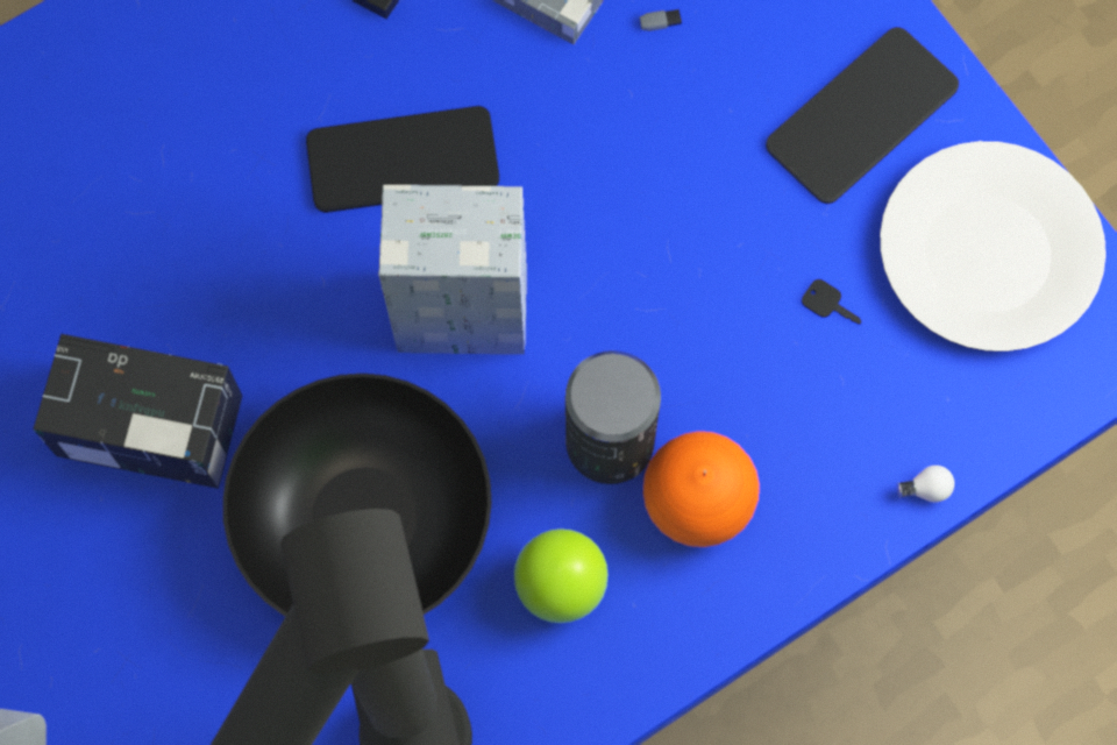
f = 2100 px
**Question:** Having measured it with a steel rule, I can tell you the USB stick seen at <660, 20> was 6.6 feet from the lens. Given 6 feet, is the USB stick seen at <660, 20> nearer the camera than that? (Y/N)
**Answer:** N

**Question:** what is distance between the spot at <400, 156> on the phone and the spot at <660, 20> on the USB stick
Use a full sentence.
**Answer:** Going straight from the spot at <400, 156> on the phone to the spot at <660, 20> on the USB stick covers 0.9 feet.

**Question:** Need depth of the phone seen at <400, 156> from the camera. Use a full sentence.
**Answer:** Relative to the camera, the phone seen at <400, 156> sits at a depth of 6.5 feet.

